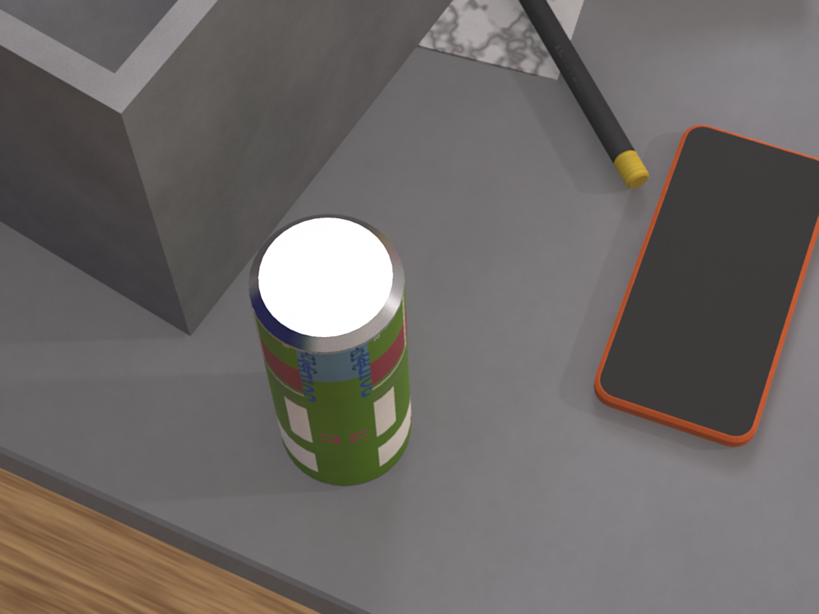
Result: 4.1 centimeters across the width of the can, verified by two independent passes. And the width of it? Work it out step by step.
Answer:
Real size = 4.1 cm (as stated)
So the width is 4.1 cm.
